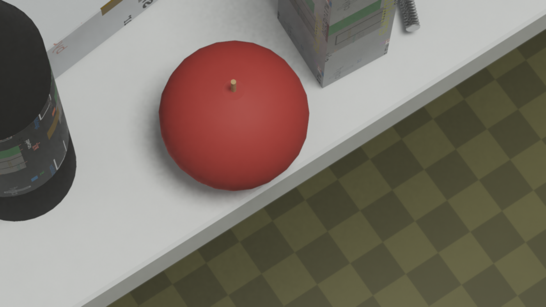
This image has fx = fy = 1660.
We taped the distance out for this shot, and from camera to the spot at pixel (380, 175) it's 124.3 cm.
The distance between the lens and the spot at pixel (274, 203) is 123.4 cm.
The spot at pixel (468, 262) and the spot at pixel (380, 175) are 9.2 cm apart.
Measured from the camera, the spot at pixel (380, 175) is 124.3 cm away.
